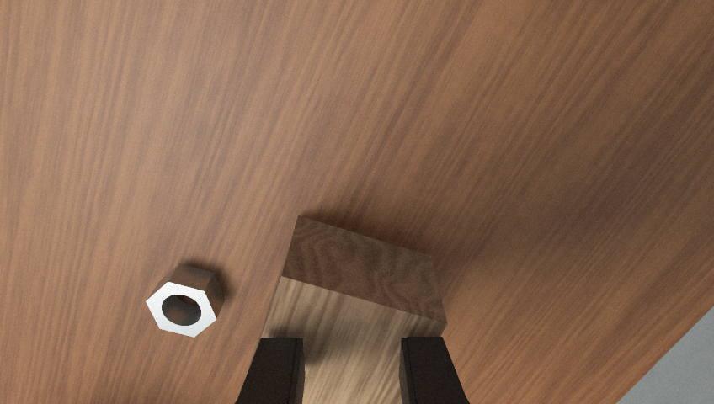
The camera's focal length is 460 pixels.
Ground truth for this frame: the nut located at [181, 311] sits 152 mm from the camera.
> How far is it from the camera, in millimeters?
No need to estimate: it's 152 mm.
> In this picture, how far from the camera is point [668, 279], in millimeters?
149 mm from the camera.
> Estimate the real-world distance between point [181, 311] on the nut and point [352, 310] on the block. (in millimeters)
I get 68 mm.
